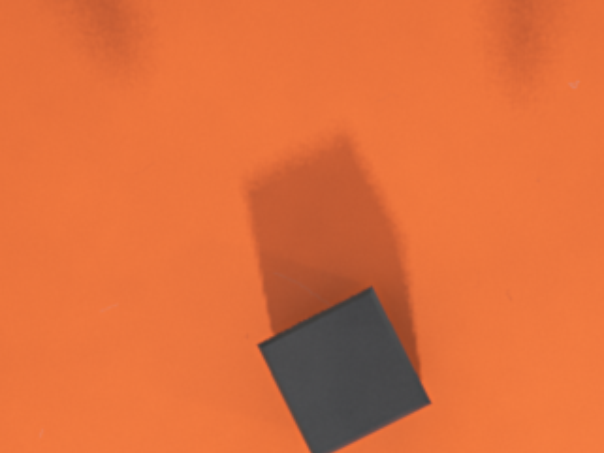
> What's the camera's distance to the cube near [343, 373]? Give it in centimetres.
17.7 cm, roughly.
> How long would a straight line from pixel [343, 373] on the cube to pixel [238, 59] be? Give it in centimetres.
Approximately 9.5 cm.
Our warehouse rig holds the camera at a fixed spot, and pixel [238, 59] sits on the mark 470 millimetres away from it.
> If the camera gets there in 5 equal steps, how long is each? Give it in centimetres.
It works out to 9.4 cm.
